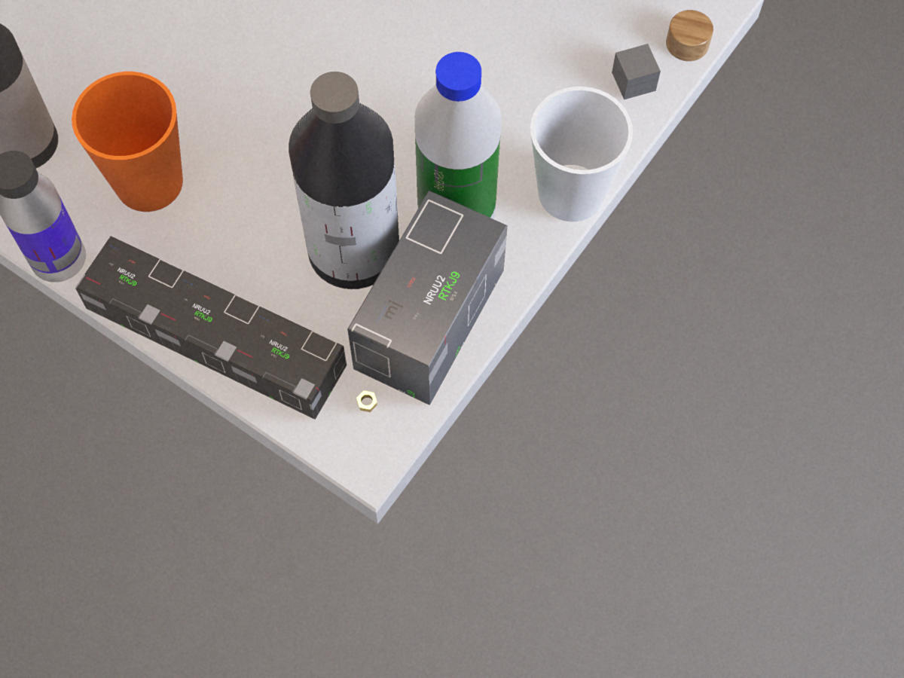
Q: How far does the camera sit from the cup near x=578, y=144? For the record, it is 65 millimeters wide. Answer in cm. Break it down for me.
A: Real size: about 6.5 cm (from the question)
Edge pixels: (530, 131), (617, 172)
Size in the image = sqrt((617 - 530)^2 + (172 - 131)^2) = 96 px
Focal length: about 1430 px
Depth = focal length * real size / size in the image = 1430 * 6.5 / 96 = 96.8 cm
